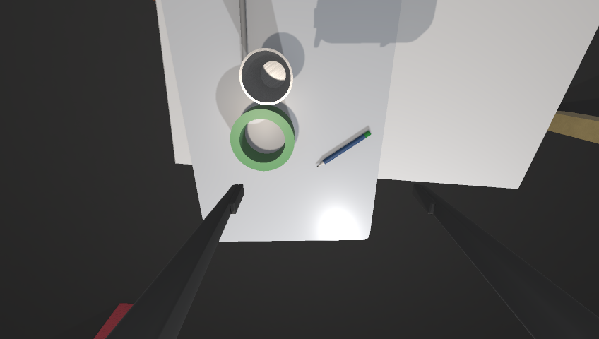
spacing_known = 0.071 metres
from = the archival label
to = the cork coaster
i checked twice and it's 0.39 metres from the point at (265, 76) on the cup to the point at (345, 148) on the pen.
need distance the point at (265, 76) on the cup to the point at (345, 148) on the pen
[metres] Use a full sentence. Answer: Measured in 3D, the distance from the point at (265, 76) on the cup to the point at (345, 148) on the pen is 0.39 m.
